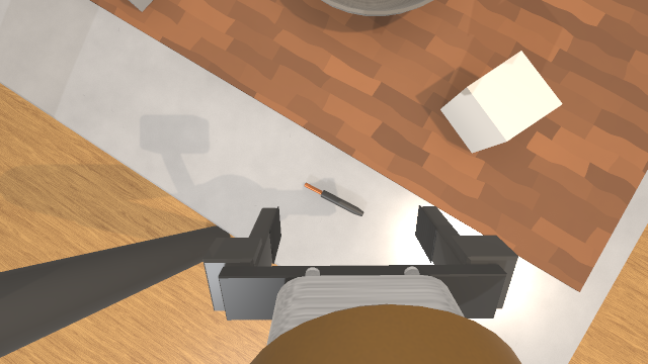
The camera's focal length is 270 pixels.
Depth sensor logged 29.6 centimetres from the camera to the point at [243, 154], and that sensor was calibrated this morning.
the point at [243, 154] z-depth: 29.6 centimetres.
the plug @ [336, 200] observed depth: 28.1 centimetres.
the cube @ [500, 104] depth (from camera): 23.1 centimetres.
